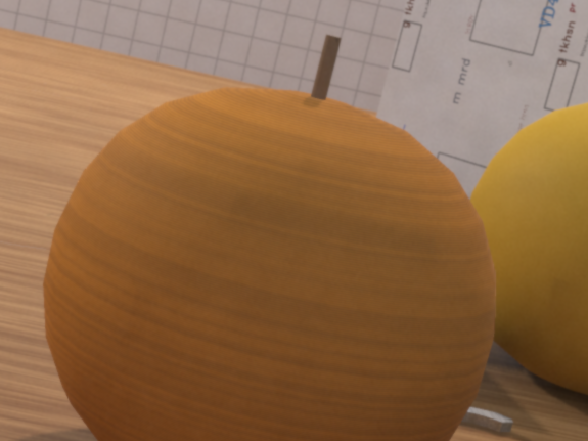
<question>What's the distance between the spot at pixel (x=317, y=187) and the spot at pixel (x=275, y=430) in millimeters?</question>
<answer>35 mm.</answer>
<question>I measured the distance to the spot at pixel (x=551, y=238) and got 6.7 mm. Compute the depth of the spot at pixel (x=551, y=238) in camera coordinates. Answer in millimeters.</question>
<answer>About 329 mm, going by the photo. Is 6.7 mm a typo?</answer>
